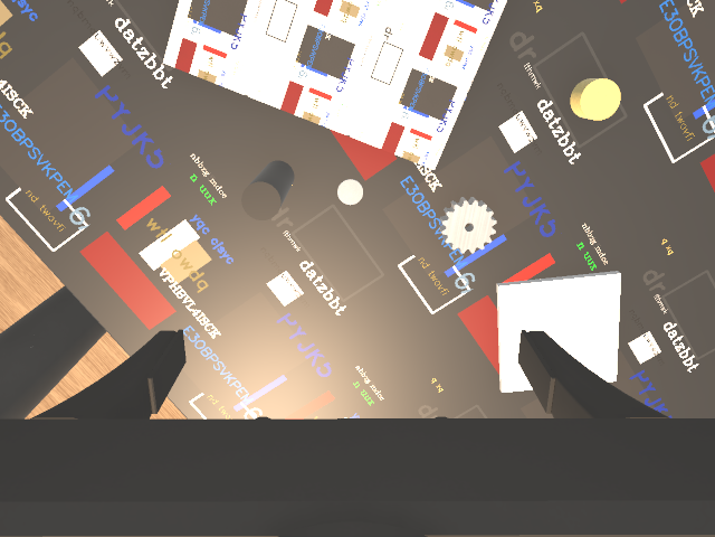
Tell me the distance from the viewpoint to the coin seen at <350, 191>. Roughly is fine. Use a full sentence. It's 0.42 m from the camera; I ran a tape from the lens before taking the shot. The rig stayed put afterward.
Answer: The coin seen at <350, 191> sits 0.42 m from the camera.
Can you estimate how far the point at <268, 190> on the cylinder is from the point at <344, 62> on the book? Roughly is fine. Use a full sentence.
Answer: The 3D distance between the point at <344, 62> on the book and the point at <268, 190> on the cylinder comes to 0.11 m.
